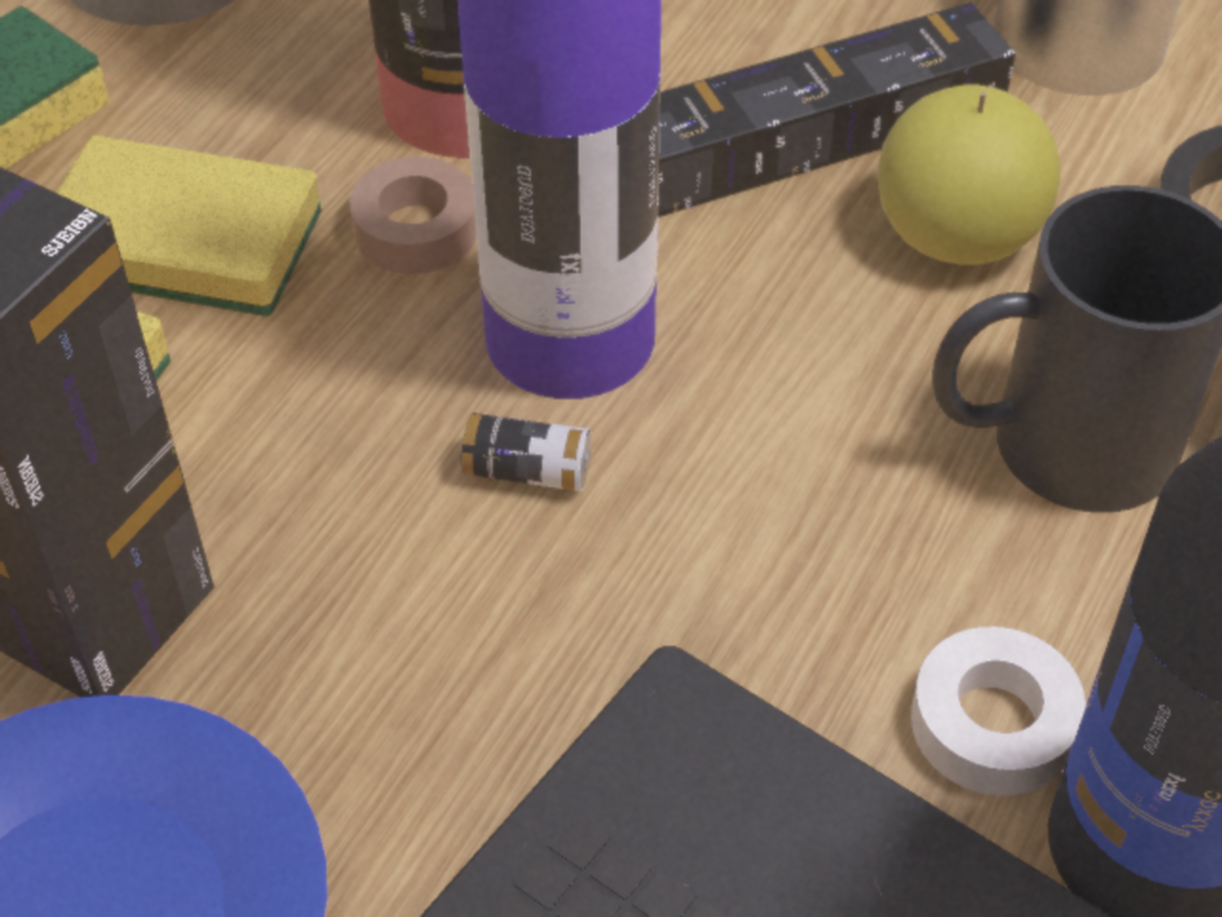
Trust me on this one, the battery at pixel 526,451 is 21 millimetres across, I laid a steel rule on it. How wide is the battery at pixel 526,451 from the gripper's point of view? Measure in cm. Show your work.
True size = 2.1 cm (from the question)
Answer: 2.1 cm
